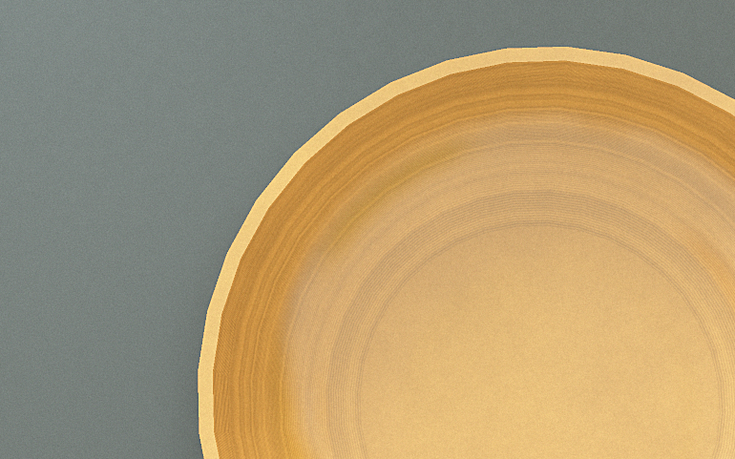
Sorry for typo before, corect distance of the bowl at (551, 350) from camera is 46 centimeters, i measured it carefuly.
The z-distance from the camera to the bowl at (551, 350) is 46 centimeters.
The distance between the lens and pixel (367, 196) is 45.4 centimeters.
